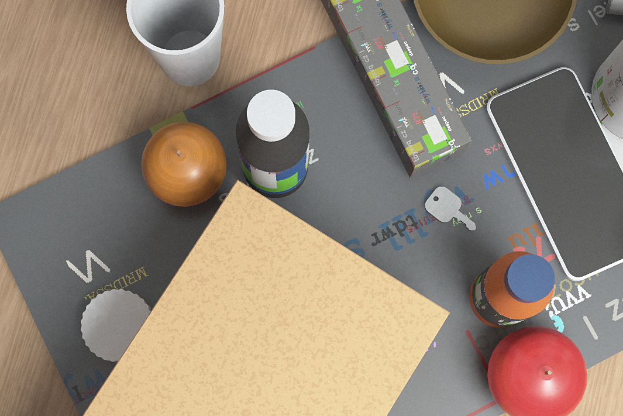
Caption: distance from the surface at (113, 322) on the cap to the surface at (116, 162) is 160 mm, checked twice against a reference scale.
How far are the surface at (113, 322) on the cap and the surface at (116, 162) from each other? 160 mm, as you mentioned.
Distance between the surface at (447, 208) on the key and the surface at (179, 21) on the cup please I get 319 mm.
